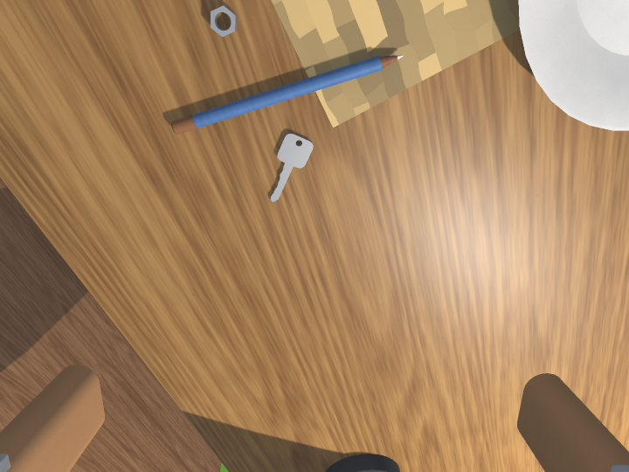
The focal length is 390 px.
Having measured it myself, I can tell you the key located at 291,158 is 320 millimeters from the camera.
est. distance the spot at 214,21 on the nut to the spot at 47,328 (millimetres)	612
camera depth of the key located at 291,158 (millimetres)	320
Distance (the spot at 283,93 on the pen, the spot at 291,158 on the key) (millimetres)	52
